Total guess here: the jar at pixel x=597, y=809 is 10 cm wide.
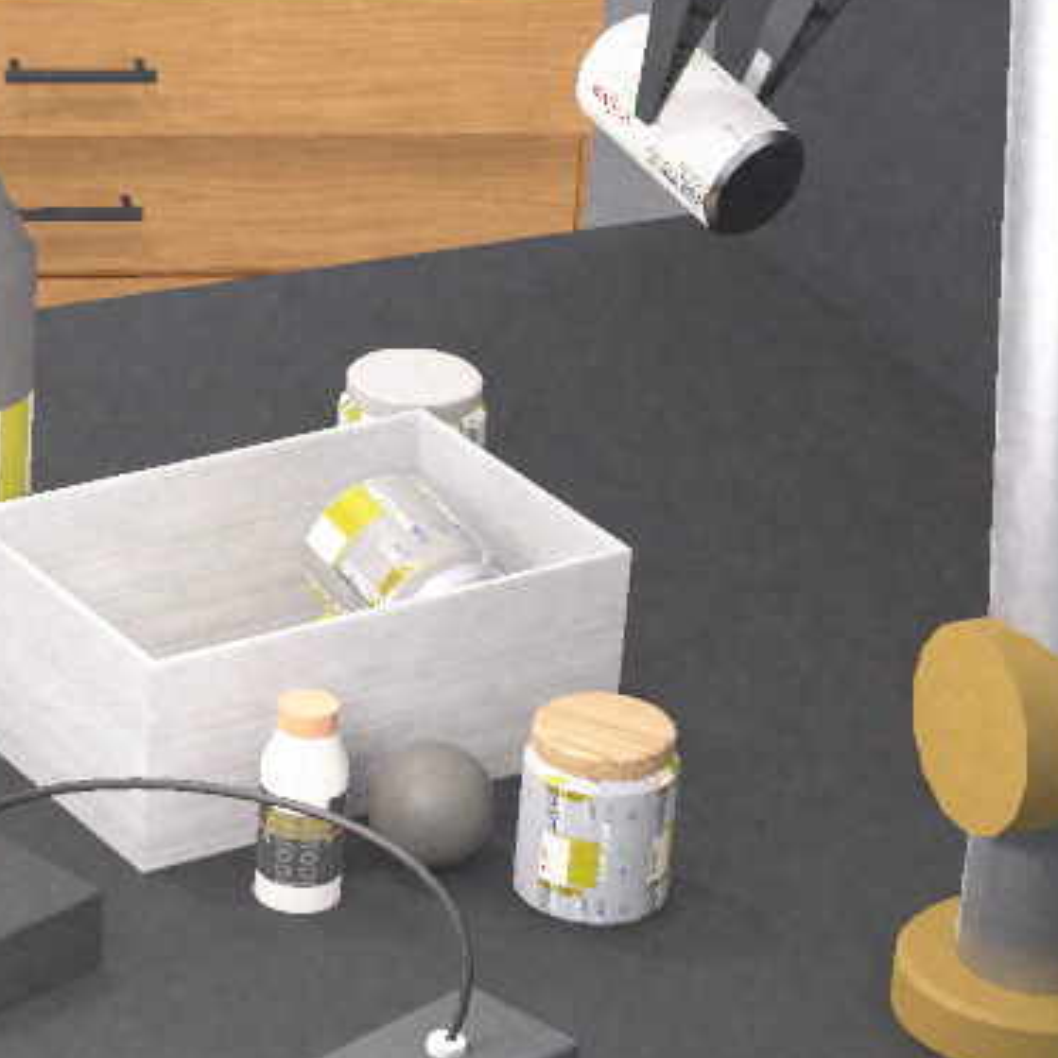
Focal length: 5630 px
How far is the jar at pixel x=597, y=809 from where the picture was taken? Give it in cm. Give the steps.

True size: about 7.9 cm
Edges: (519, 802), (674, 817)
Size in pixels = sqrt((674 - 519)^2 + (817 - 802)^2) = 156 px
Depth = focal length * true size / size in pixels = 5630 * 7.9 / 156 = 285.1 cm
